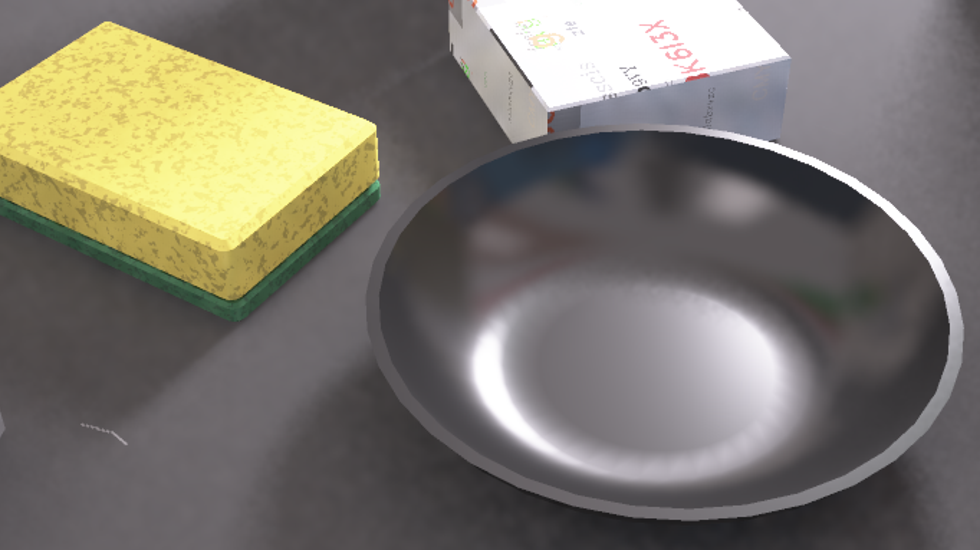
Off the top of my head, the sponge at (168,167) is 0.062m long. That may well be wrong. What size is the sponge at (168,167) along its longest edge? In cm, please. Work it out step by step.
Distance: about 41.0 cm
Endpoints: (5, 85), (335, 237)
Span in the image = sqrt((335 - 5)^2 + (237 - 85)^2) = 363 px
Focal length: about 1580 px
Actual span = distance * span in the image / focal length = 41.0 * 363 / 1580 = 9.4 cm
